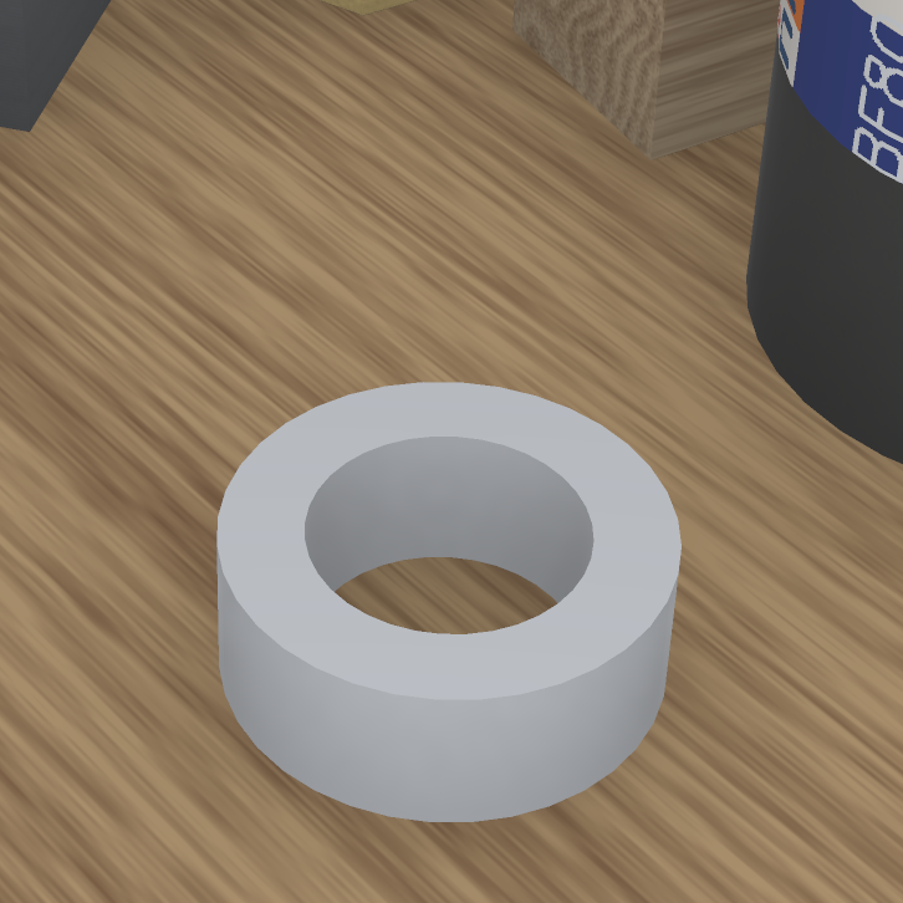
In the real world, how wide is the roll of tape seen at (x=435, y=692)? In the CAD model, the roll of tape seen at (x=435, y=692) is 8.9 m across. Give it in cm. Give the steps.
8.9 m can't be right, so I'll go by the picture.
Distance ≈ 32.9 cm
Edge pixels: (218, 602), (674, 602)
Apparent size = 674 − 218 = 456 px
Focal length ≈ 3040 px
Real size = distance × apparent size / focal length = 32.9 × 456 / 3040 = 4.9 cm
